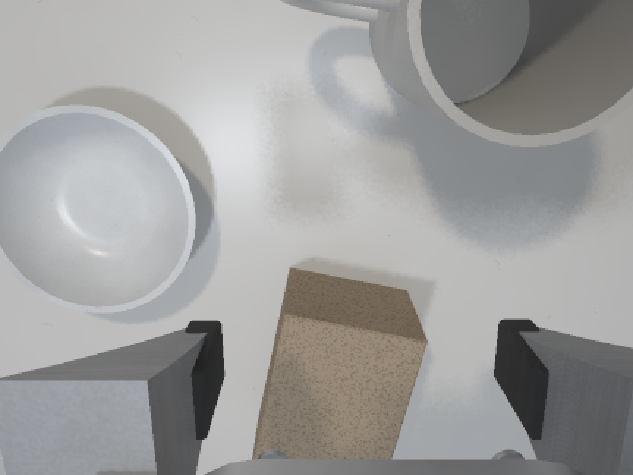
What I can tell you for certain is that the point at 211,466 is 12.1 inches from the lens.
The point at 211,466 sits 12.1 inches from the camera.
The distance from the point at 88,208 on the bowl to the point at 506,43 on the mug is 7.5 inches.
